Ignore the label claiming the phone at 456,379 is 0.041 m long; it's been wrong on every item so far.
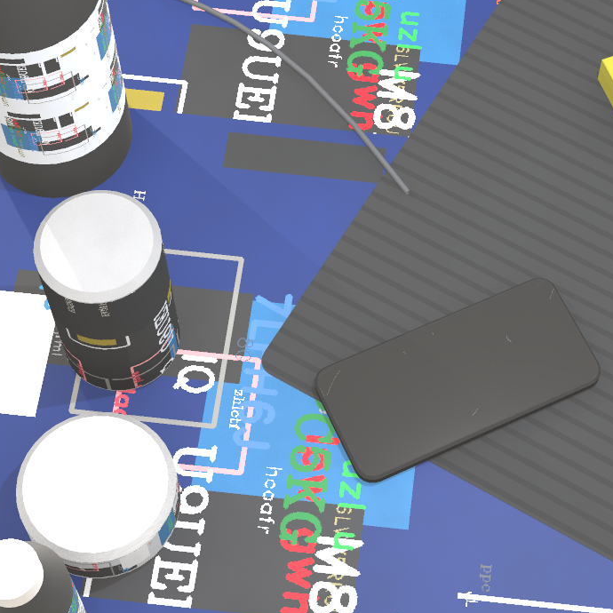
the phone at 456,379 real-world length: 0.153 m
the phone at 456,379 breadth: 0.074 m
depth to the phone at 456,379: 1.035 m
